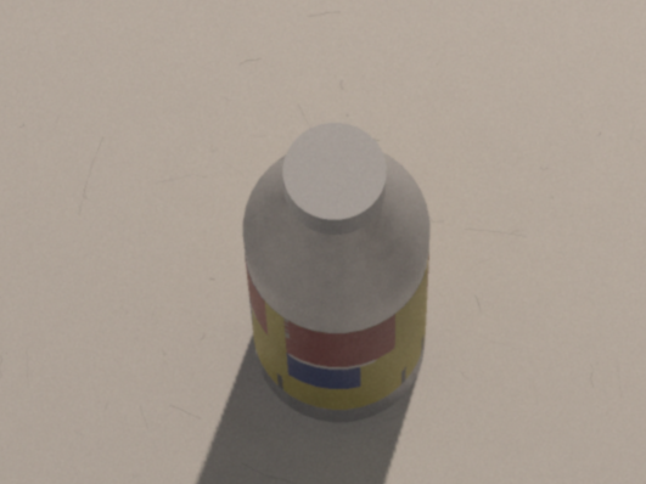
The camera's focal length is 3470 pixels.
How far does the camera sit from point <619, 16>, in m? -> 1.189
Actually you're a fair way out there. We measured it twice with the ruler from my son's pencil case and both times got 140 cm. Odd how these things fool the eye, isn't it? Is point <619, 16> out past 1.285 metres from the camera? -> Yes.
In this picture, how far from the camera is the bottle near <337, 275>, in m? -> 1.206
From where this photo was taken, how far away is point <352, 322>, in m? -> 1.229
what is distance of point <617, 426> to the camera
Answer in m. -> 1.343
